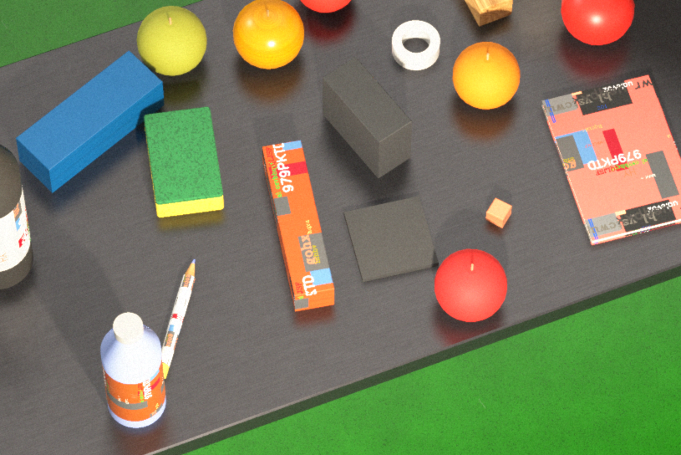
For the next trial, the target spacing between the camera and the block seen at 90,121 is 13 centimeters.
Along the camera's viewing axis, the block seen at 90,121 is 363 centimeters out.
